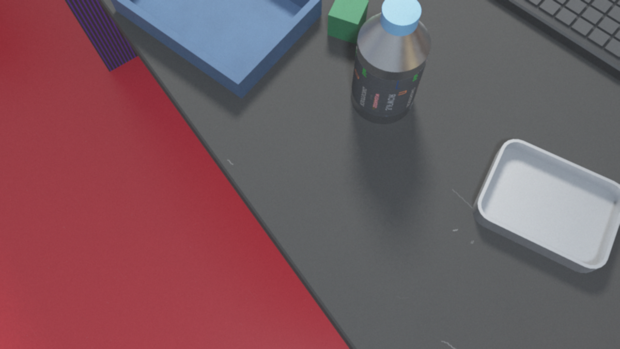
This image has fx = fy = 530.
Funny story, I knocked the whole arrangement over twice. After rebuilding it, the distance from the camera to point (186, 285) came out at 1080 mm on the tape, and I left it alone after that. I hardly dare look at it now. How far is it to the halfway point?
540 mm.
